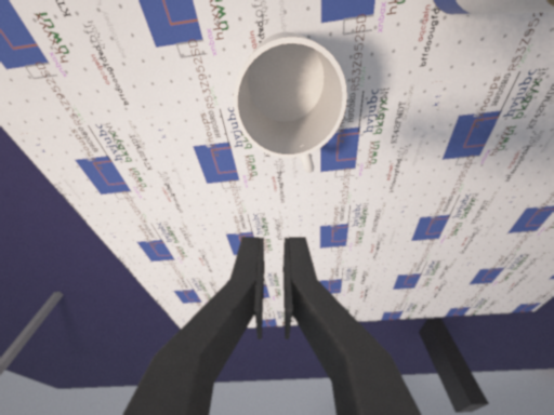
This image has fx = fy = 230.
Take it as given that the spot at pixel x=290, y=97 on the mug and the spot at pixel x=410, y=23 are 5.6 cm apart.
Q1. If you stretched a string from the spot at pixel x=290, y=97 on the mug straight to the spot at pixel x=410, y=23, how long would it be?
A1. 5.6 cm.

